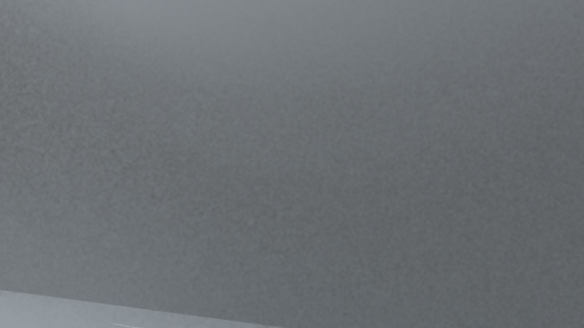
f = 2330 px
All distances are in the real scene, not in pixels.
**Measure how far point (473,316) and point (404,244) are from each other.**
It's about 2.6 cm.

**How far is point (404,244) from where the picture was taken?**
Point (404,244) sits about 61 cm away.

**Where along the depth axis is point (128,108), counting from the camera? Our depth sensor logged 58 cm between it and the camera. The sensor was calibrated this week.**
I'll go with the given 58 cm.

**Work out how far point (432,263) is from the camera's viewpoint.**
That's 57.2 cm.

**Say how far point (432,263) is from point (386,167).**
It comes to 2.7 cm.

